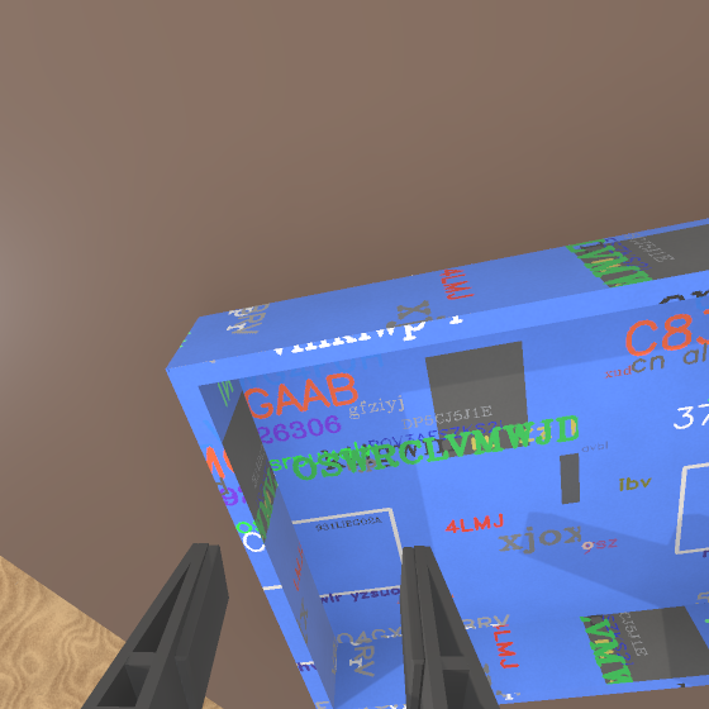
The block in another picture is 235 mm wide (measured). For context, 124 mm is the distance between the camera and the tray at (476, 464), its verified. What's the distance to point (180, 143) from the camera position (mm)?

94 mm

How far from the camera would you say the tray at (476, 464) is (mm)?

124 mm

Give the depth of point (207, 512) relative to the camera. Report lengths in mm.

137 mm

